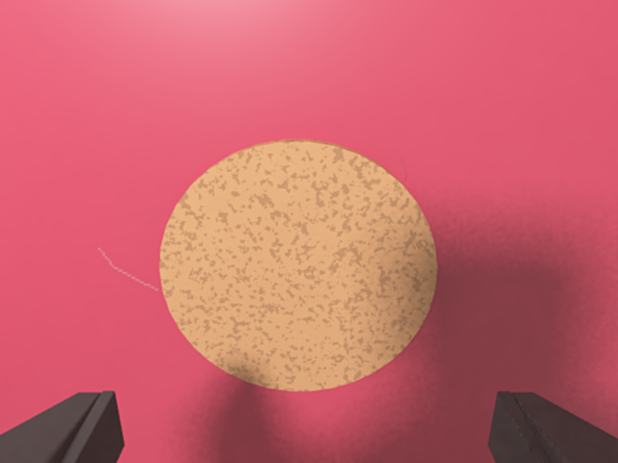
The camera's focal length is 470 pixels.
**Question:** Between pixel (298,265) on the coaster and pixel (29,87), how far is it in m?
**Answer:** 0.095 metres

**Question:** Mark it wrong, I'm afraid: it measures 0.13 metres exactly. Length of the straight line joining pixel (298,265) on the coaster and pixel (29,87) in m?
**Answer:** 0.13 metres

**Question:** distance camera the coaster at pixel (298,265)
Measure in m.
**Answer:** 0.207 metres

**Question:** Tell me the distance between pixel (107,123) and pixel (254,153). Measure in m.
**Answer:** 0.061 metres

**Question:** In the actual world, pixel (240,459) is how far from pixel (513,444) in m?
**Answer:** 0.185 metres

